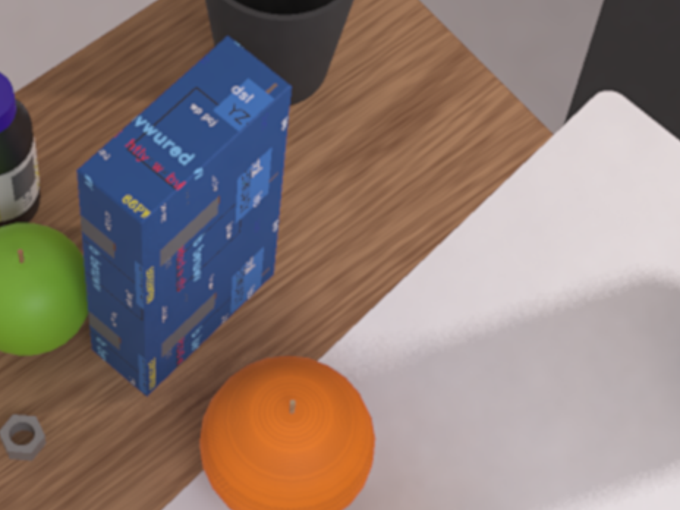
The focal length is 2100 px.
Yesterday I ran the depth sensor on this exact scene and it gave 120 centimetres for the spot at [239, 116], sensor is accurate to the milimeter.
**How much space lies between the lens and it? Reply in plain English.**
The spot at [239, 116] has a depth from the camera of 120 centimetres.

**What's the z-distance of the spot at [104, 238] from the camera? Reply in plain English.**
The camera is separated from the spot at [104, 238] by 122.2 centimetres.

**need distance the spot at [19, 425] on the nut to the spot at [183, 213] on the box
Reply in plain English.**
The spot at [19, 425] on the nut and the spot at [183, 213] on the box are 22.9 centimetres apart.

